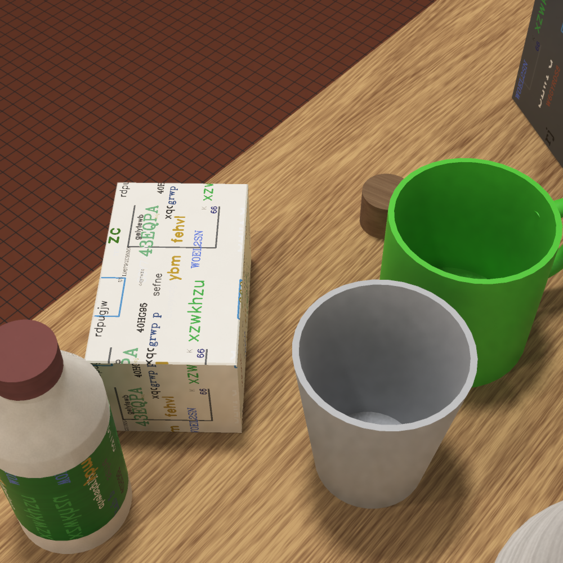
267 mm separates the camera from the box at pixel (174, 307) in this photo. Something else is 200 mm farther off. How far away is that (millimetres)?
467 mm
